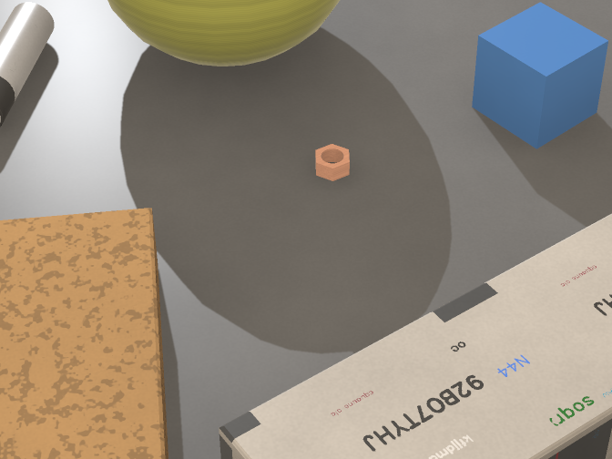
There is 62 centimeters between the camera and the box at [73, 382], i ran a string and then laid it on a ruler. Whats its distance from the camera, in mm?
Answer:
620 millimetres
